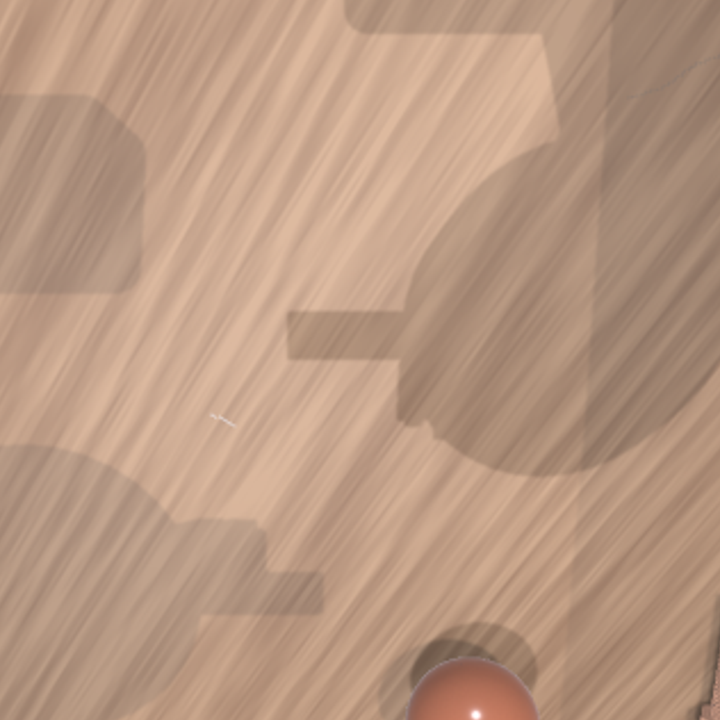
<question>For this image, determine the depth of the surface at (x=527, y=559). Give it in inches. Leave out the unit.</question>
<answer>9.2</answer>
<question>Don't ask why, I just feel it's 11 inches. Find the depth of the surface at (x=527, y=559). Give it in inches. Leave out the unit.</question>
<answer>9.2</answer>
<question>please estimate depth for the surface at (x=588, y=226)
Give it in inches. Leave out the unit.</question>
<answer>8.6</answer>
